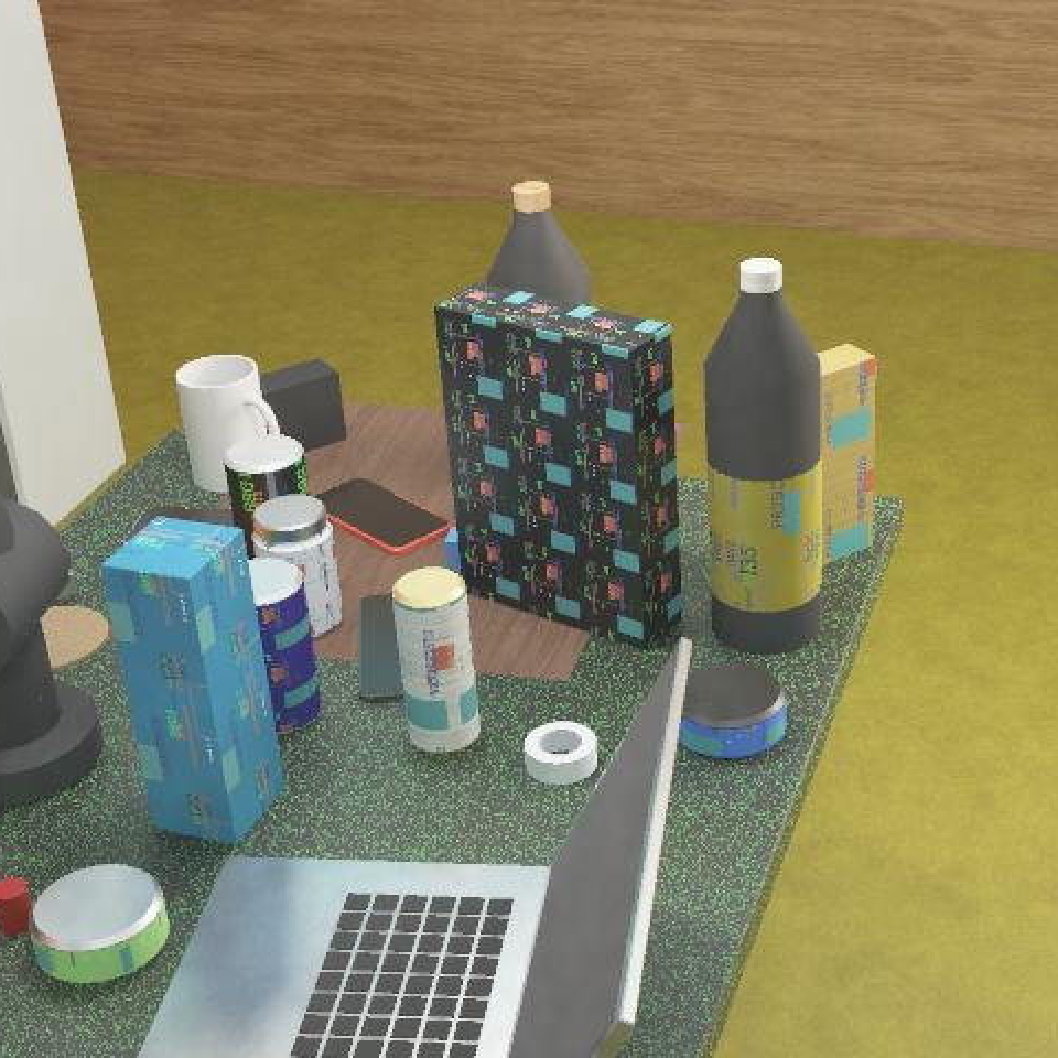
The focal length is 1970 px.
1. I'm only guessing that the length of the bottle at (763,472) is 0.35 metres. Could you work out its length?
Along its longest axis, the bottle at (763,472) measures 0.32 metres.
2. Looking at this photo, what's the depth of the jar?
The jar has a depth from the camera of 1.56 metres.
